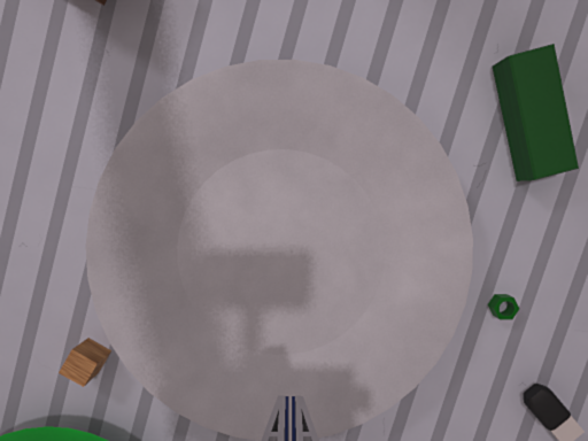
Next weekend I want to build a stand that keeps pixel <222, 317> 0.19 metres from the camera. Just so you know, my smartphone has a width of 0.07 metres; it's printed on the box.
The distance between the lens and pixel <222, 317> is 0.249 metres.
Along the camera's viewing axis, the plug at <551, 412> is 0.249 metres out.
